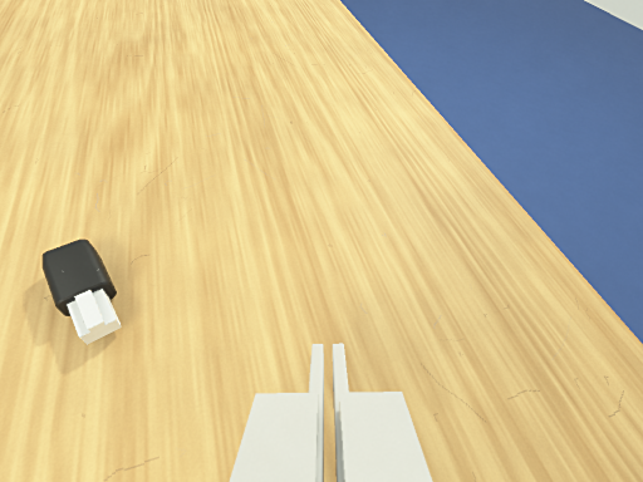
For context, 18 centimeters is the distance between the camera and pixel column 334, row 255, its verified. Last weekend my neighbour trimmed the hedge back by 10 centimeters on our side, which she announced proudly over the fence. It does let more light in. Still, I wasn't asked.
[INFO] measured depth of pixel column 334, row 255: 18 centimeters
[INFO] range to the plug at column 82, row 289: 13.6 centimeters
